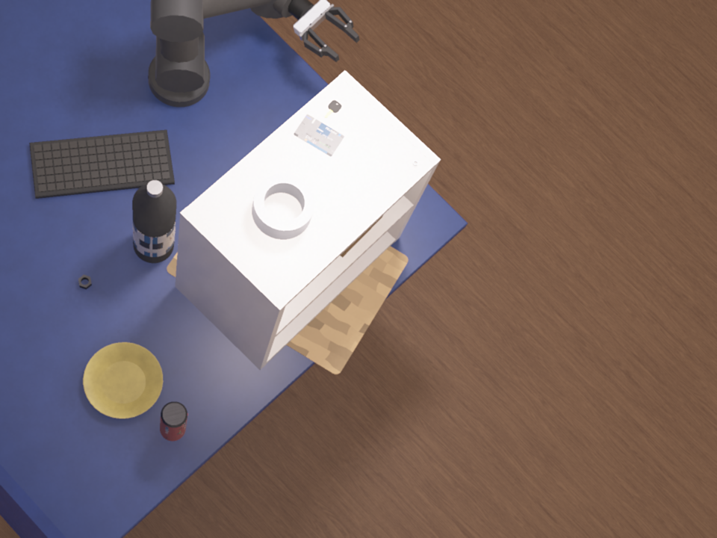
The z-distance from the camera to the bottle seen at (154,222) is 2.48m.
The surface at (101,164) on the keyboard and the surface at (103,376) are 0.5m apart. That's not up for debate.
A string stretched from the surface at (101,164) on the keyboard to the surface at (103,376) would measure 0.5m.
